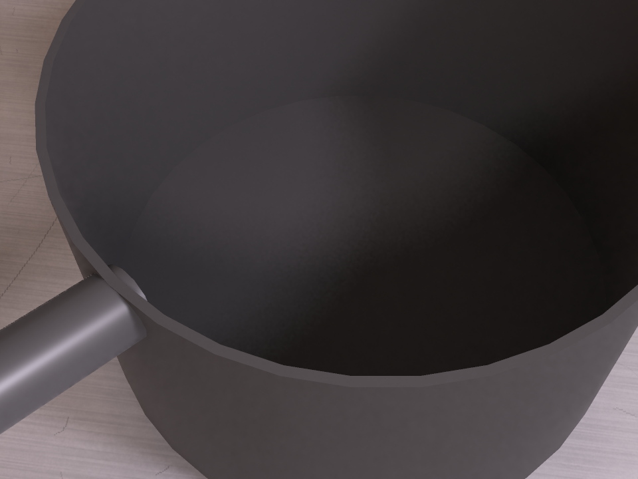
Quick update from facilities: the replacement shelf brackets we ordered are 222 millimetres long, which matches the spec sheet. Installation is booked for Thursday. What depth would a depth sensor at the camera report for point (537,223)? 408 millimetres
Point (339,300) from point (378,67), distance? 107 millimetres
